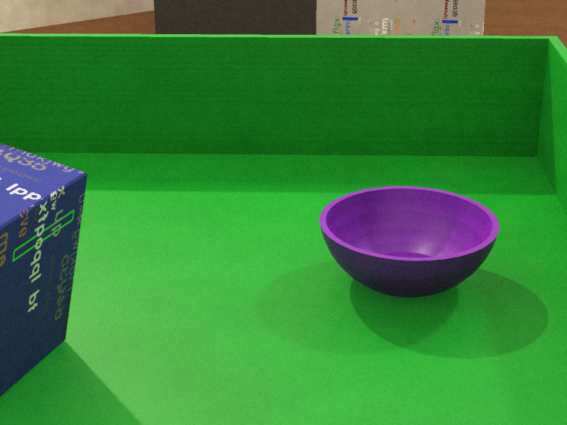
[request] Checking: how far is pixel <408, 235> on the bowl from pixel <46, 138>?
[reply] 0.246 m.
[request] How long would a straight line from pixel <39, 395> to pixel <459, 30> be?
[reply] 1.842 m.
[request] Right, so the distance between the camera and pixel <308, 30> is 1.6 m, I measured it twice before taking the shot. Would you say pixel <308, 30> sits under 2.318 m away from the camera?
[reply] Yes.
